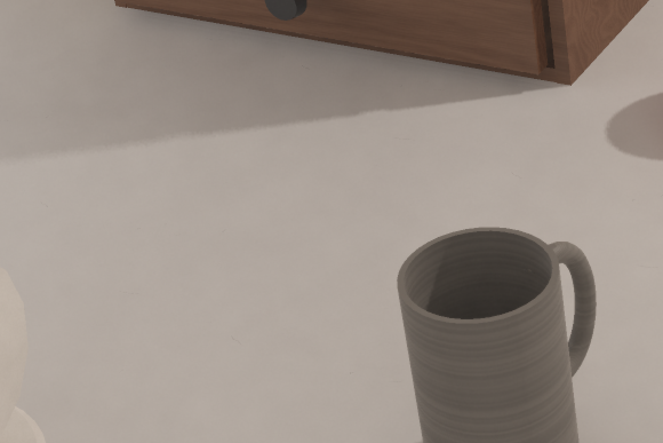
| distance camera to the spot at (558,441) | 895 millimeters. |
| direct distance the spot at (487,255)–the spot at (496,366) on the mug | 68 millimeters. |
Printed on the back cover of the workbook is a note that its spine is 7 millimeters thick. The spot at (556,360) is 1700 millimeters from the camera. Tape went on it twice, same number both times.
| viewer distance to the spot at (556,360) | 1700 millimeters. |
